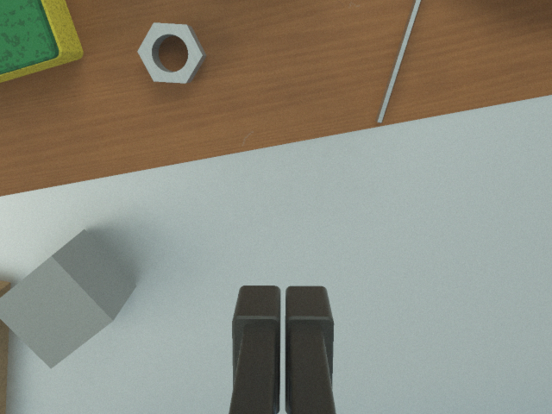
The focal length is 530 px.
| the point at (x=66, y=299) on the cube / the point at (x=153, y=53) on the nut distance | 0.12 m |
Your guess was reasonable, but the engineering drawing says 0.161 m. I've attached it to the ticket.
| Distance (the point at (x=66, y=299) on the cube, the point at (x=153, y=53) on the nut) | 0.161 m |
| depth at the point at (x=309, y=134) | 0.353 m |
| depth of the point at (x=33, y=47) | 0.297 m |
